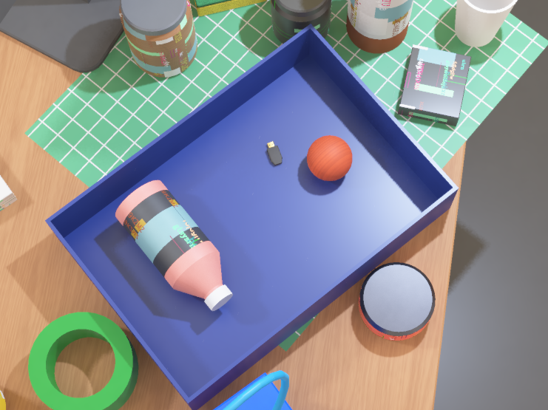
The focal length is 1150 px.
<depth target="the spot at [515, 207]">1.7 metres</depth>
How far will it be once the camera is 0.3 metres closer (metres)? 1.4
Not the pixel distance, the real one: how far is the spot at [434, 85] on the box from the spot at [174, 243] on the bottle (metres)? 0.3
